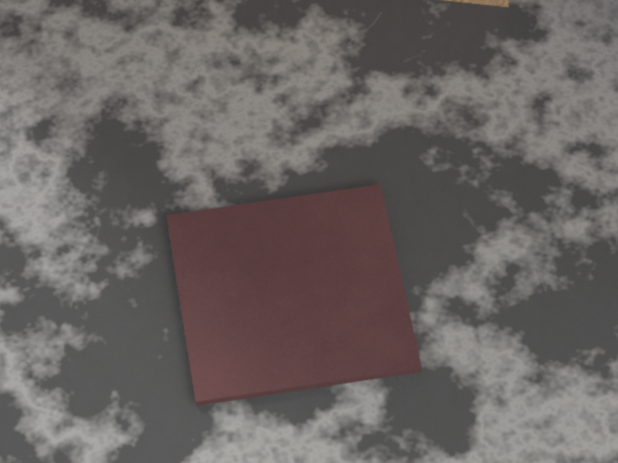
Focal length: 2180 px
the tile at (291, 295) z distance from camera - 0.73 m
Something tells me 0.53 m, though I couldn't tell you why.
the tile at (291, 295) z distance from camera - 0.73 m
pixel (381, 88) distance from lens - 0.78 m
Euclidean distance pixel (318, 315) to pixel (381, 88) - 0.1 m
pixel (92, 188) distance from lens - 0.76 m
